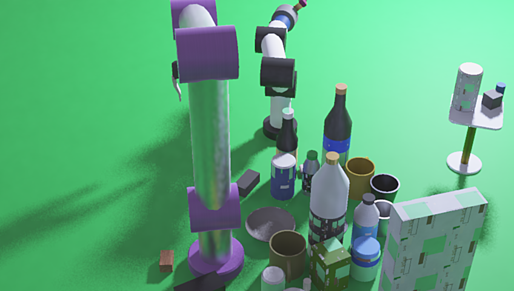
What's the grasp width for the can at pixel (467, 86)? 0.2 ft
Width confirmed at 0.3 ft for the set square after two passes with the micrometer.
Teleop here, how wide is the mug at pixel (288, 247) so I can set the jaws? 0.3 ft
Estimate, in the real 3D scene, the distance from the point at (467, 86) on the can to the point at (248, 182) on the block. 2.1 ft
